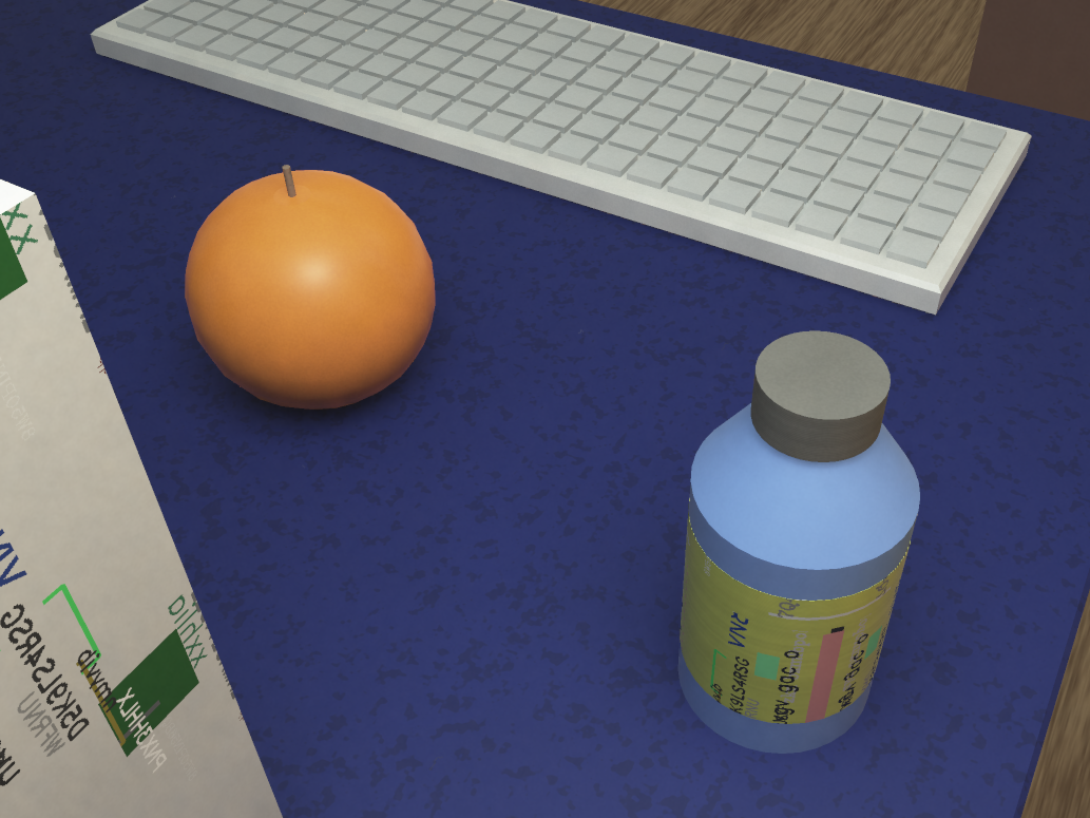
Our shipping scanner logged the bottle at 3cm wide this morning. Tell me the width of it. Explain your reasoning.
Actual size = 3.0 cm (given)
Answer: 3.0 cm
